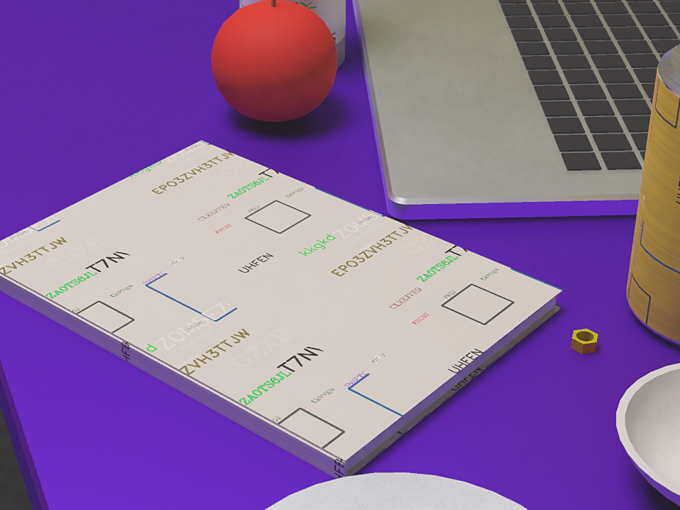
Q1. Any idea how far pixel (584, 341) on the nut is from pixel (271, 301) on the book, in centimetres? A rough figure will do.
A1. 13 cm

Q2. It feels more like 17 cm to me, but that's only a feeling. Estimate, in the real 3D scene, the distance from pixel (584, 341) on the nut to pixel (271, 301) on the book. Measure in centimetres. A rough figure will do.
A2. 13 cm

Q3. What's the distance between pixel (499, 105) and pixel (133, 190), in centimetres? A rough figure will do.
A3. 20 cm

